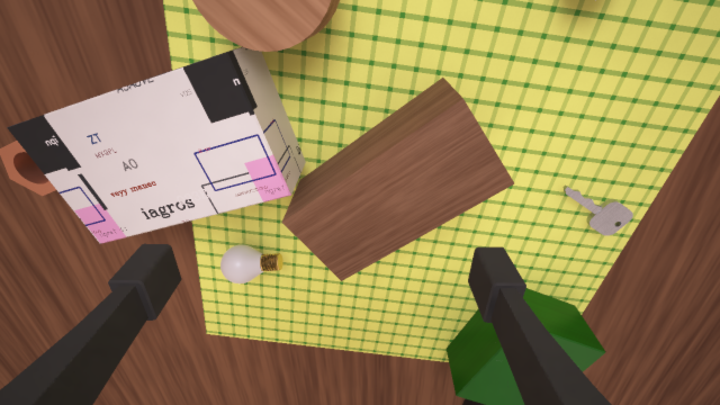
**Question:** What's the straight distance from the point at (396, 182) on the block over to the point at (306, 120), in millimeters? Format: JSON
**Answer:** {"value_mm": 71}

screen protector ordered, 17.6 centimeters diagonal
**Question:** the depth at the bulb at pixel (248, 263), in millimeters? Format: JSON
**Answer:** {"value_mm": 226}

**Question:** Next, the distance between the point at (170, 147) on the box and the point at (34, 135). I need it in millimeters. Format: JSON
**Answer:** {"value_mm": 64}

